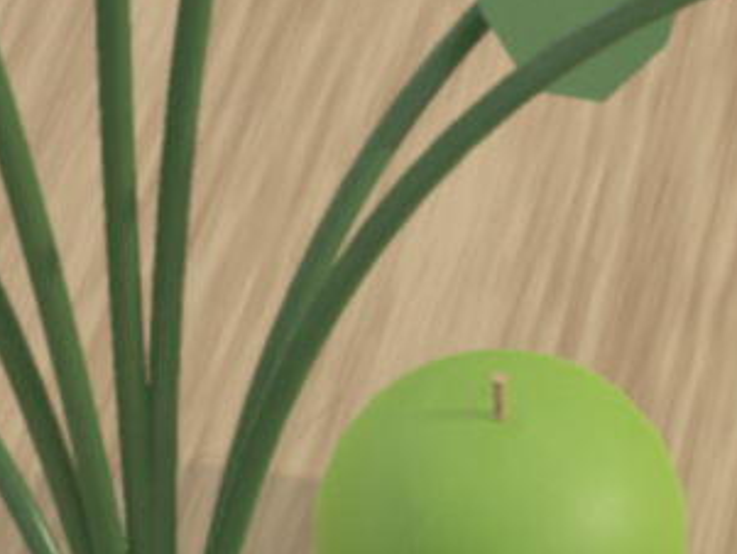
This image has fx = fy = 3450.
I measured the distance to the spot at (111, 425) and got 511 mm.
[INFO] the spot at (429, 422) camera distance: 448 mm
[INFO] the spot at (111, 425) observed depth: 511 mm
